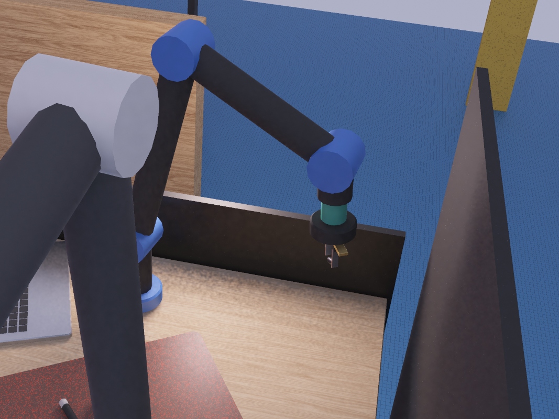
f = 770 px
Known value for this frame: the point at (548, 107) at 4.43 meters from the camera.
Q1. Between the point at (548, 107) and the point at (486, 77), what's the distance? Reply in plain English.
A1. Taking depth into account, the point at (548, 107) and the point at (486, 77) are 3.35 meters apart.

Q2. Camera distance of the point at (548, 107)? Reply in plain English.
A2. The camera is separated from the point at (548, 107) by 4.43 meters.

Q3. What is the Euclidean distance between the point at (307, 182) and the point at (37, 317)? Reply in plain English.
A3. The segment joining the point at (307, 182) and the point at (37, 317) has a length of 2.16 meters.

